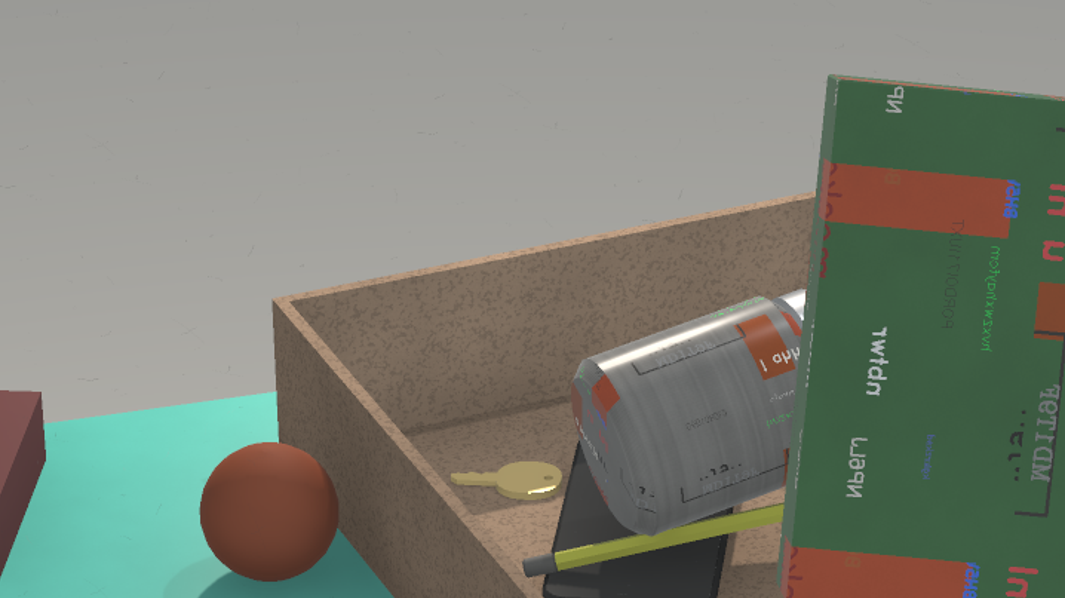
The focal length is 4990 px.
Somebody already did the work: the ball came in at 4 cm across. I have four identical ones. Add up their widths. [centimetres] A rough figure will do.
16
